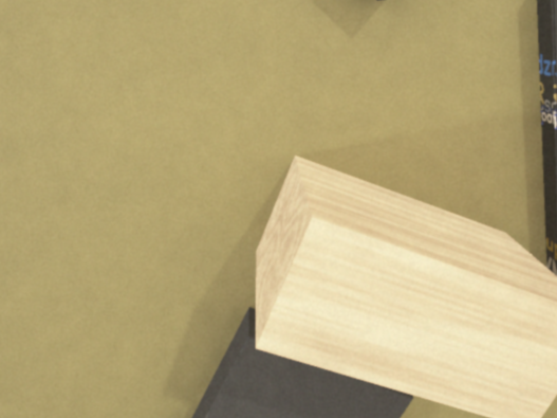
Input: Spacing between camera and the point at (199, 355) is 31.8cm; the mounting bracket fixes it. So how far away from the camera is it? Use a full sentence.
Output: The point at (199, 355) has a depth from the camera of 31.8cm.
